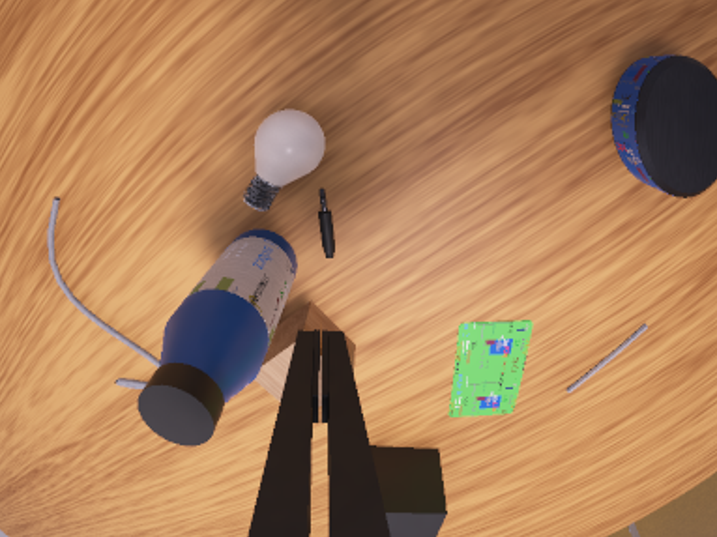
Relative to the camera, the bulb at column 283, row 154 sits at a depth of 19 cm.
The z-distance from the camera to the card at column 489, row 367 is 28 cm.
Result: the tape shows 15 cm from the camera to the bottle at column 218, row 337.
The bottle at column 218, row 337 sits 15 cm from the camera.
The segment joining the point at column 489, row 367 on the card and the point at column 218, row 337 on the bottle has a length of 21 cm.
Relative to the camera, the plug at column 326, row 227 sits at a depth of 24 cm.
